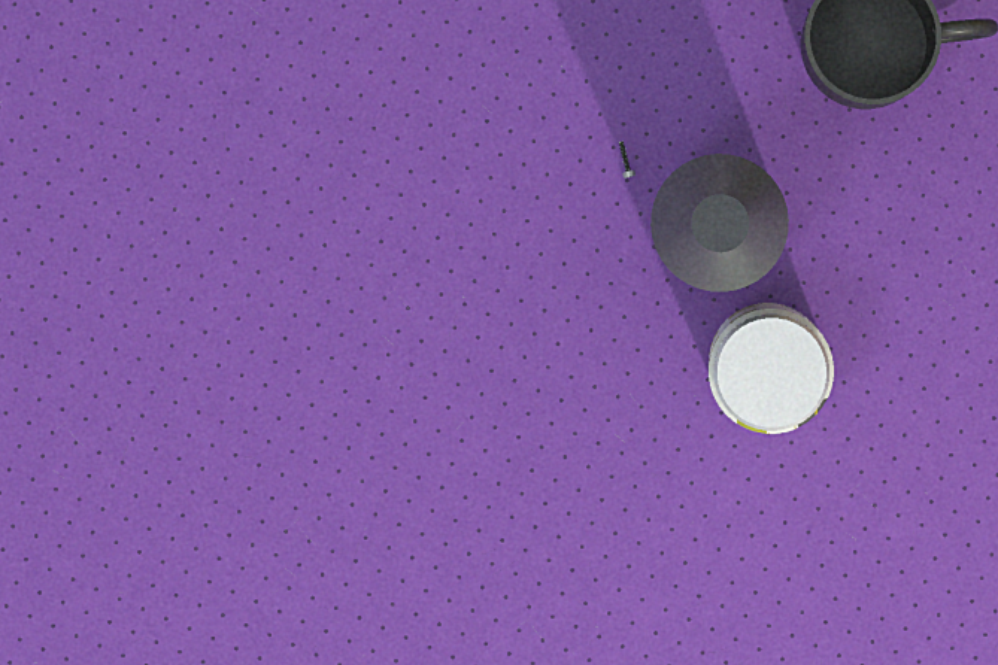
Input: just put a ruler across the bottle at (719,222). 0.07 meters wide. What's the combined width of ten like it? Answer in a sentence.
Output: That comes to 0.7 meters.
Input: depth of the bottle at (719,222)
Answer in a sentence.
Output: The depth at the bottle at (719,222) is 1.67 meters.
